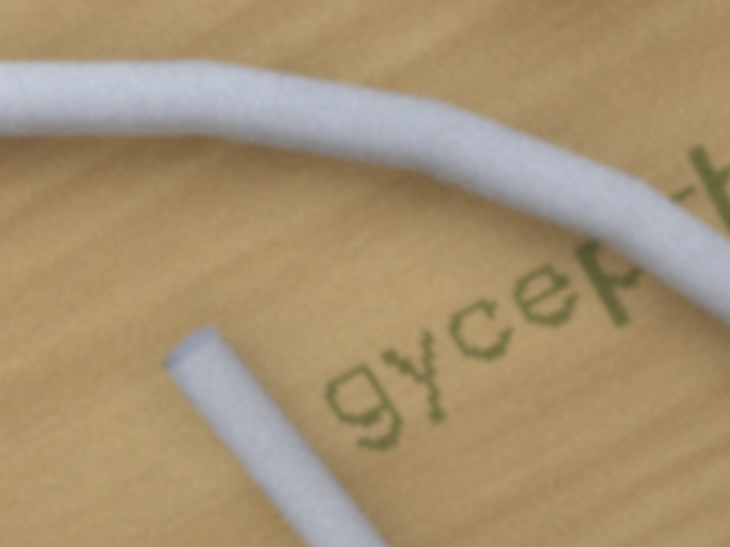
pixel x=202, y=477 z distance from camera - 0.14 meters
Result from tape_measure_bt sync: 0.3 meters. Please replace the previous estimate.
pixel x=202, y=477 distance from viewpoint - 0.3 meters
